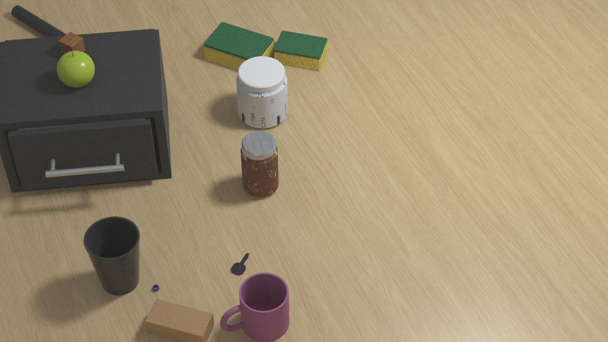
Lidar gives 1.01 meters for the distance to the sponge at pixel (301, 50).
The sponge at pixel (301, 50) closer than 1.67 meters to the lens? yes
